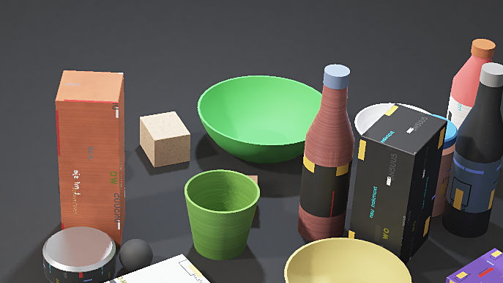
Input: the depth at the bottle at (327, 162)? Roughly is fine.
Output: 1.4 m
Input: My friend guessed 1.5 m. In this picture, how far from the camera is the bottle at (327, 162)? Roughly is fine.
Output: 1.4 m
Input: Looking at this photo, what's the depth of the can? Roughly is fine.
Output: 1.3 m
